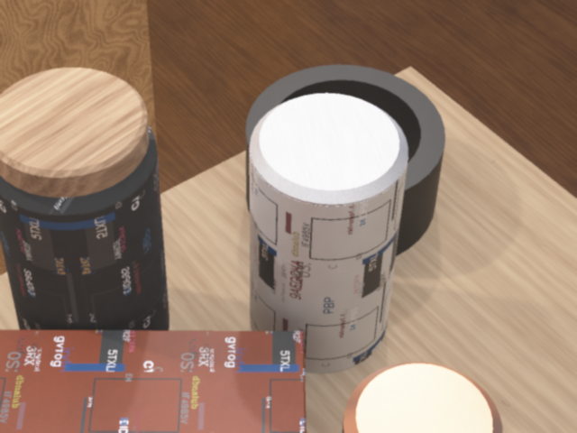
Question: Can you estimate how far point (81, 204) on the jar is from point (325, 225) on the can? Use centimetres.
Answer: around 9.8 cm

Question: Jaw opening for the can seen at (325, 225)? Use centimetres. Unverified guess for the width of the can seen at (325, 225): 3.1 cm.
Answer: around 6.4 cm

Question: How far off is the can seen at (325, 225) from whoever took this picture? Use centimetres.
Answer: around 51.8 cm

